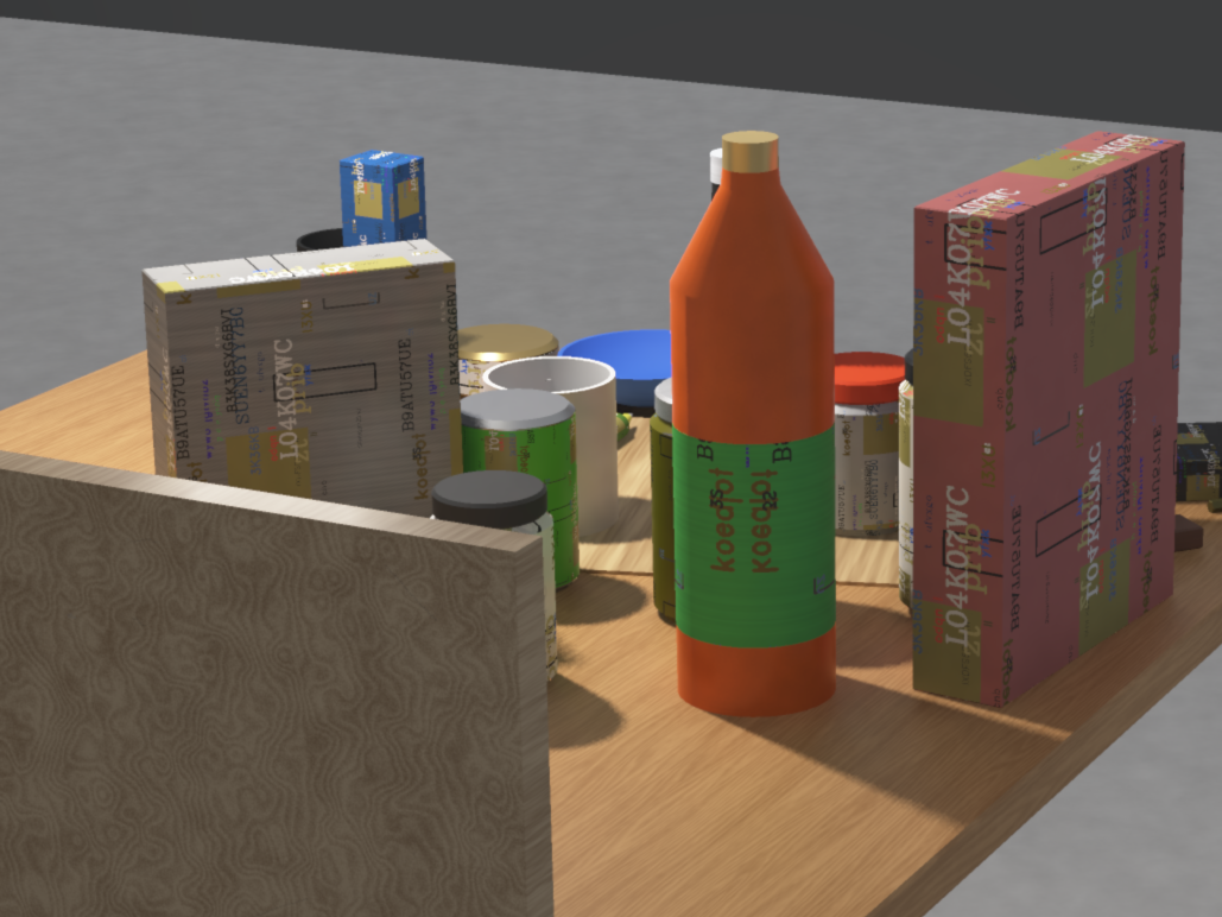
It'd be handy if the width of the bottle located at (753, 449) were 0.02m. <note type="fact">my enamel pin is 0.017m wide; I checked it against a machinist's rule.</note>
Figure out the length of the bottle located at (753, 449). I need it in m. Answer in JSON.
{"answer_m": 0.32}
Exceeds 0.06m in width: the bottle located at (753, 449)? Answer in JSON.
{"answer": true}
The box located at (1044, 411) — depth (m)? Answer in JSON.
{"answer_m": 1.97}
